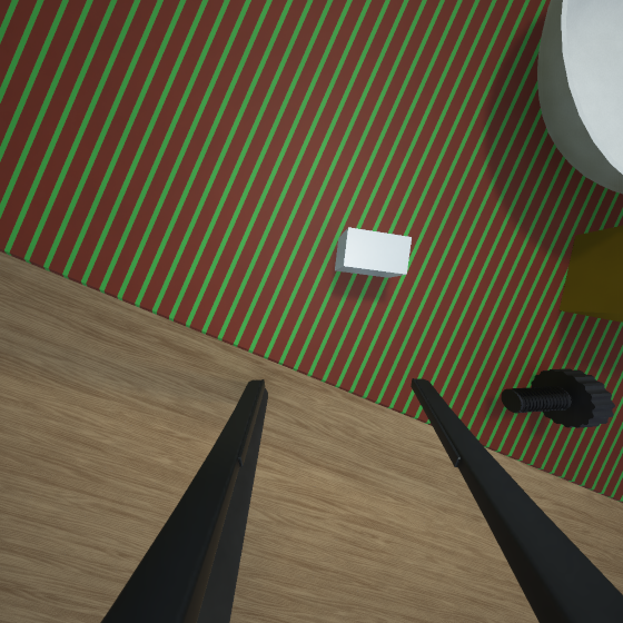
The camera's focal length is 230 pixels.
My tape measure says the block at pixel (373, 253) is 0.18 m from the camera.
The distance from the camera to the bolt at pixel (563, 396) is 0.208 m.
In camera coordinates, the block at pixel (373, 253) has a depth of 0.18 m.
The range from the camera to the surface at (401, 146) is 0.21 m.
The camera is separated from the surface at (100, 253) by 0.188 m.
